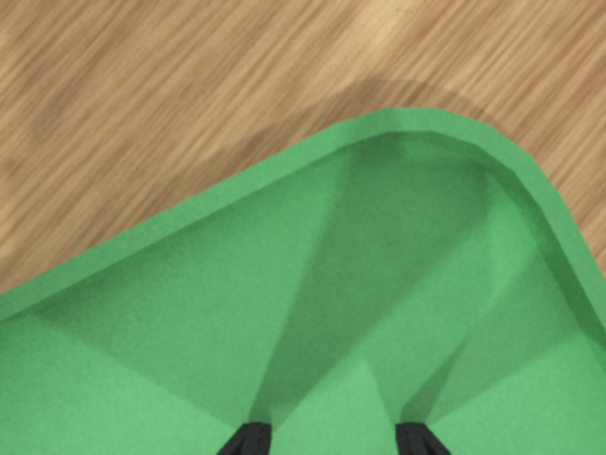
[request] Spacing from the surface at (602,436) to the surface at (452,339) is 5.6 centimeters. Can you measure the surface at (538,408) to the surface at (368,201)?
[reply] 8.4 centimeters
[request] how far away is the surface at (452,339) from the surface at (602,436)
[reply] 5.6 centimeters
